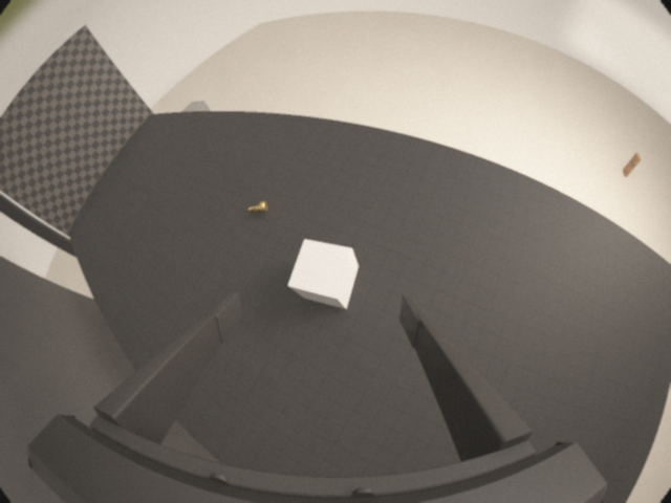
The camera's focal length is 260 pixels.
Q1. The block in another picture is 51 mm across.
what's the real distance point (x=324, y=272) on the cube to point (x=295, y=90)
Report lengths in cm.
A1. 234.6 cm

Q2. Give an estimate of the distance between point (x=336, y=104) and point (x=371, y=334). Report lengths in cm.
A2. 197.3 cm

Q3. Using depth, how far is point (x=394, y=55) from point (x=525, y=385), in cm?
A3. 286.5 cm

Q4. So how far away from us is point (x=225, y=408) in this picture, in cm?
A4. 26.3 cm

